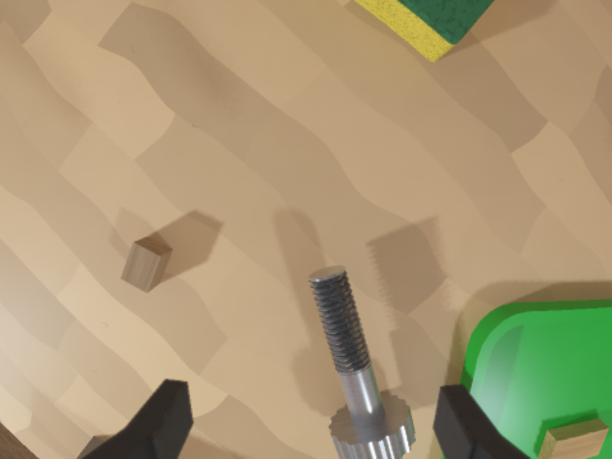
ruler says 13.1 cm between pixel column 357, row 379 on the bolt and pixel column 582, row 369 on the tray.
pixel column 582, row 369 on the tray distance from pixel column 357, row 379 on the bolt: 13.1 cm
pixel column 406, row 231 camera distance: 16 cm
